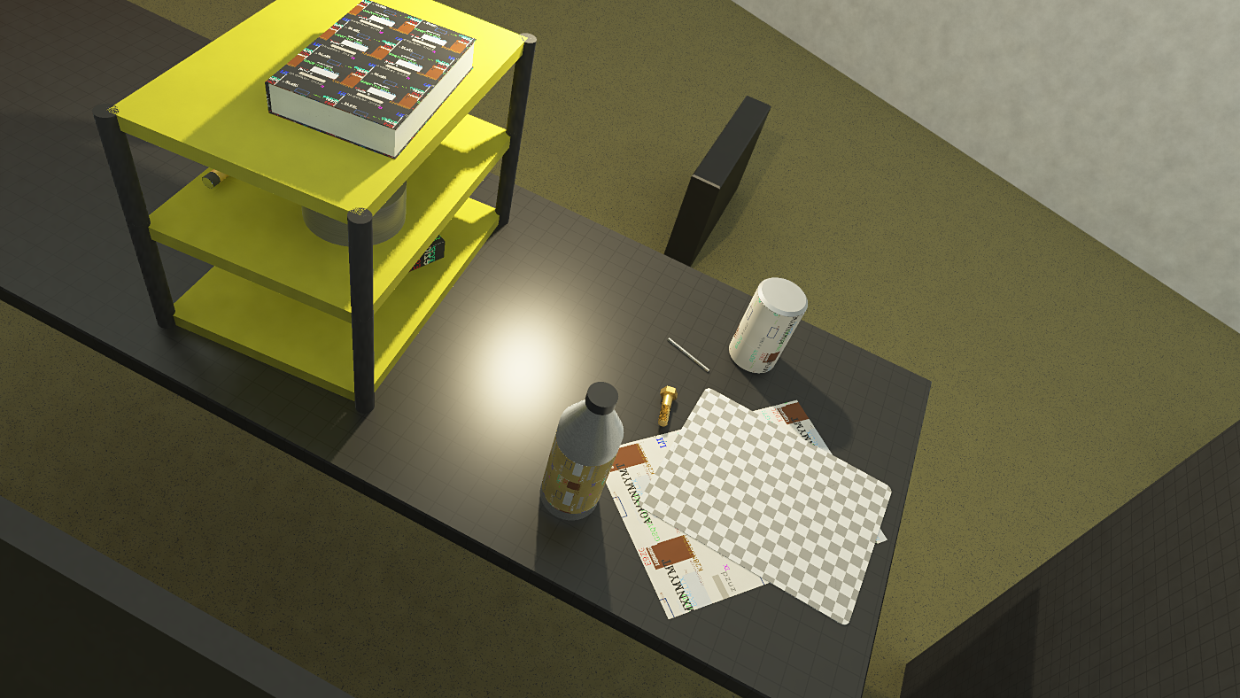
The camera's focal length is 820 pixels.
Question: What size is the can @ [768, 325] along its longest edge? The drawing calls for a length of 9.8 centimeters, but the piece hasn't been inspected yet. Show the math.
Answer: Distance ≈ 105.2 cm
Edges: (746, 370), (790, 281)
Size in pixels = √((790 − 746)² + (370 − 281)²) = 99 px
Real size = distance × size in pixels / focal length = 105.2 × 99 / 820 = 12.7 cm
